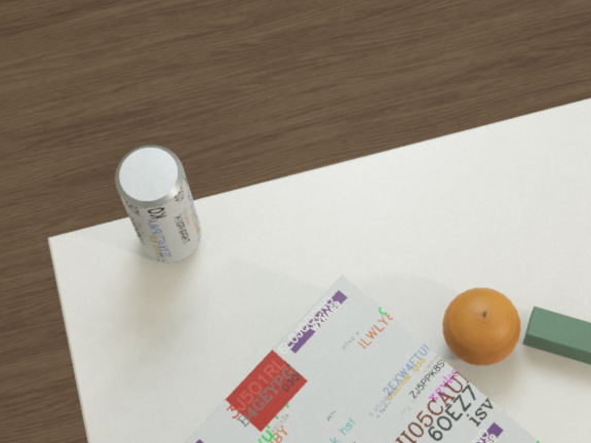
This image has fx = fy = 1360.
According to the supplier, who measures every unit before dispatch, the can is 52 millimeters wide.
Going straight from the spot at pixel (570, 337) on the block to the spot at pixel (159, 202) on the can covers 348 millimeters.
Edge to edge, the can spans 52 millimeters.
